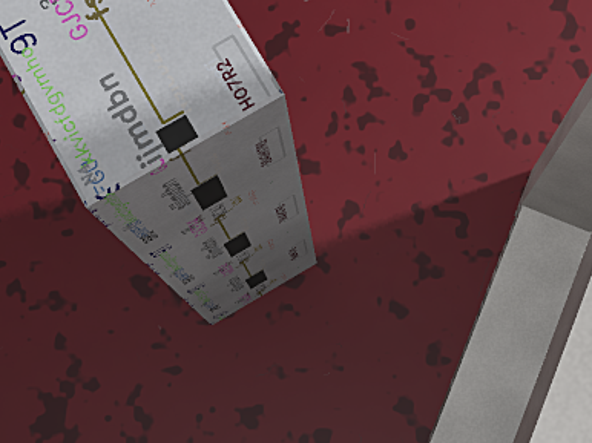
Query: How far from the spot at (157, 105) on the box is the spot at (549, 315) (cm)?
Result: about 19.9 centimetres
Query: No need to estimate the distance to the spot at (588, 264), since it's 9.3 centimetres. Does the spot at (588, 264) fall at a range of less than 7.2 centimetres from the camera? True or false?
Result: false
